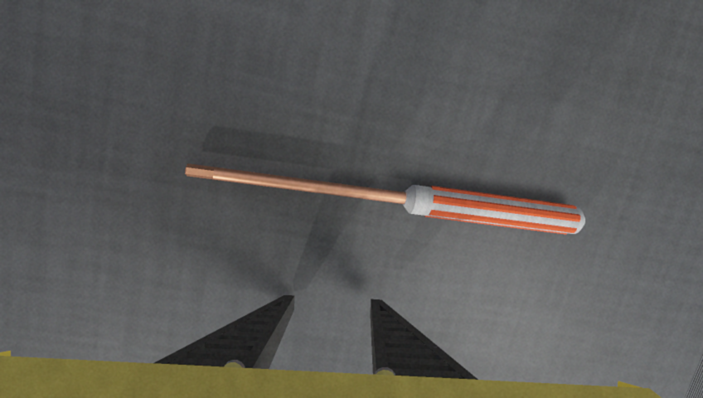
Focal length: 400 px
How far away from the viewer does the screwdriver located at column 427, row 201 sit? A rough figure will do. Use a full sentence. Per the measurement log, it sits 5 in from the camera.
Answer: The distance between the lens and the screwdriver located at column 427, row 201 is 5 in.
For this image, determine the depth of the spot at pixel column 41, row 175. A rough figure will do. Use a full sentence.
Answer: Relative to the camera, the spot at pixel column 41, row 175 sits at a depth of 5 in.
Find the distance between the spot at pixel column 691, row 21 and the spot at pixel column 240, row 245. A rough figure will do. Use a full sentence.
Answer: The Euclidean distance from the spot at pixel column 691, row 21 to the spot at pixel column 240, row 245 measures 7 in.
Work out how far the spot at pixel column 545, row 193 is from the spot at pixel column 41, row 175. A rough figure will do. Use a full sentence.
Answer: The spot at pixel column 545, row 193 and the spot at pixel column 41, row 175 are 6 in apart.
